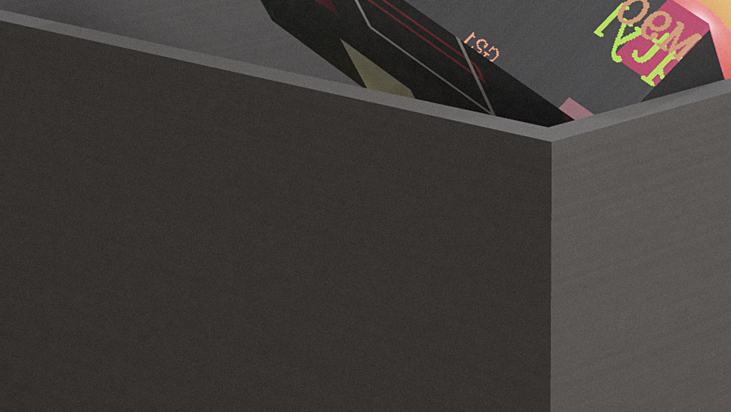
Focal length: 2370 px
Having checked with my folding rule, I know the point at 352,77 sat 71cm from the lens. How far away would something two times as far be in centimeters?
It works out to 142cm.
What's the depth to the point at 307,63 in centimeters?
The depth is 82cm.
